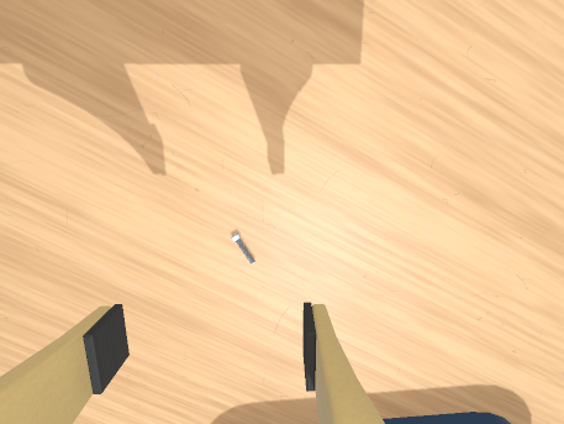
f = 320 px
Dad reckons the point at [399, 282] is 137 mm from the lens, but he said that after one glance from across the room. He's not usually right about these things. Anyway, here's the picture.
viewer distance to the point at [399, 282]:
174 mm
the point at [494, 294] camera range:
175 mm
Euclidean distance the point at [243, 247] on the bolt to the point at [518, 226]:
145 mm
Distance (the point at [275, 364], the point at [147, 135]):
144 mm
